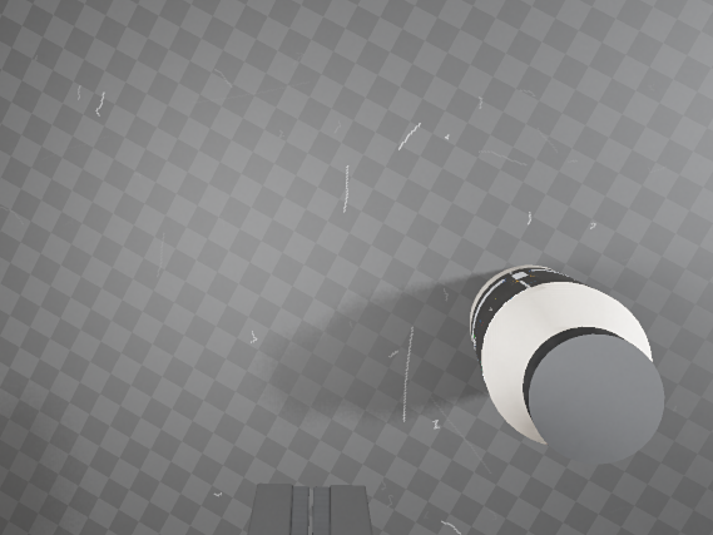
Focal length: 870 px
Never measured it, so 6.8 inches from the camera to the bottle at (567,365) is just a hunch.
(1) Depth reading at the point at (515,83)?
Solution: 13 inches
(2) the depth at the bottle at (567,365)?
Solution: 7.8 inches
